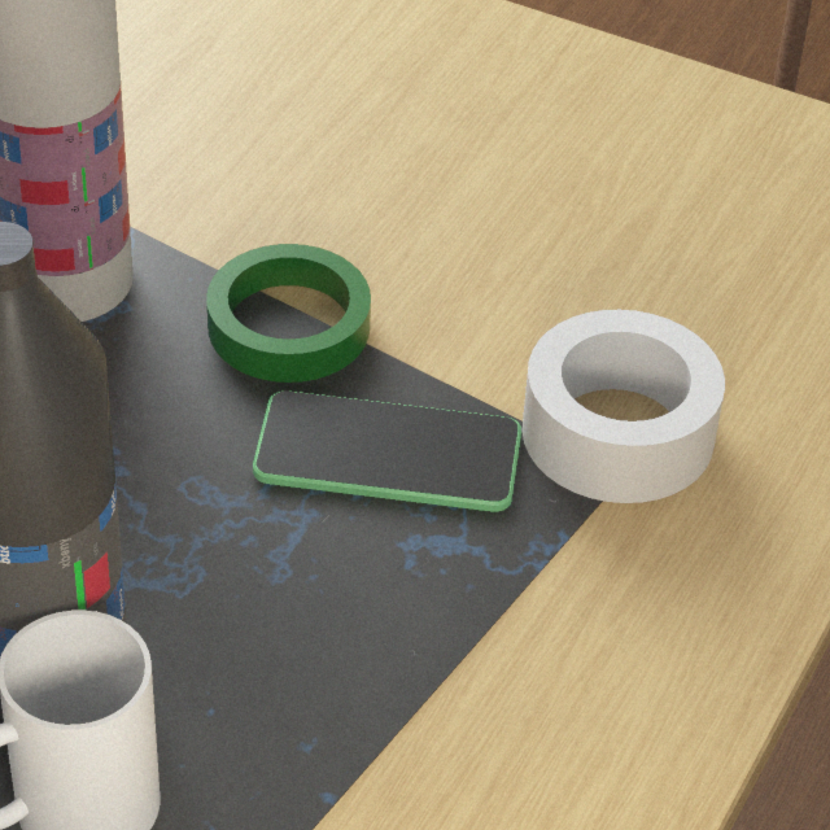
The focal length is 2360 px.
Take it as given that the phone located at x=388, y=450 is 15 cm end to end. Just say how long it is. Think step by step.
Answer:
Physical size ≈ 15.0 cm (from the question)
So the length is 15.0 cm.
